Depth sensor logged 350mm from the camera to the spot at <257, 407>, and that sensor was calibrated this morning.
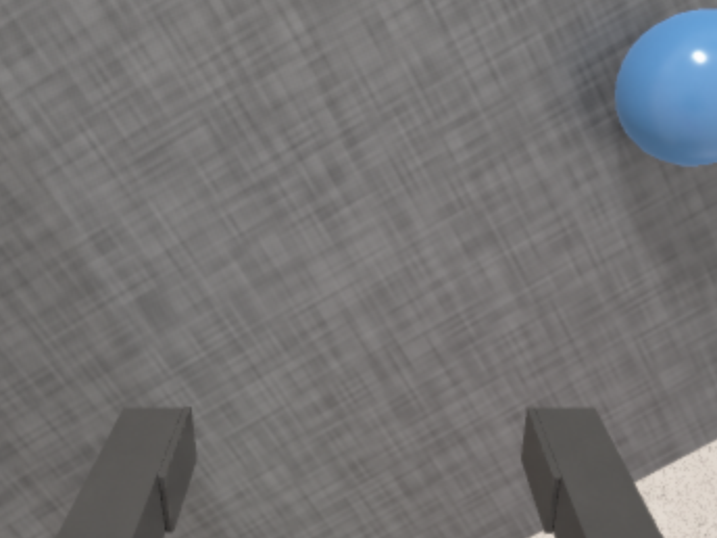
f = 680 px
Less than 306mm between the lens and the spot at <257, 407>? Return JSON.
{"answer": false}
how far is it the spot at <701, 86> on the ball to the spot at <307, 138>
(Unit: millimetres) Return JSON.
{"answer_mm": 161}
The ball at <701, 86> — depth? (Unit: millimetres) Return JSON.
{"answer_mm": 256}
